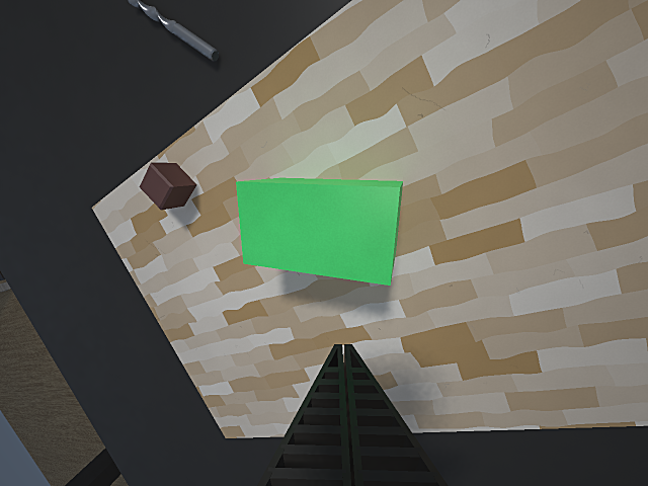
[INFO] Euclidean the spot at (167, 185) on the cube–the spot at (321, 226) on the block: 114 millimeters.
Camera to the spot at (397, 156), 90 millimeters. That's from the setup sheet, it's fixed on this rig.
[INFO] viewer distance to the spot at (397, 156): 90 millimeters.
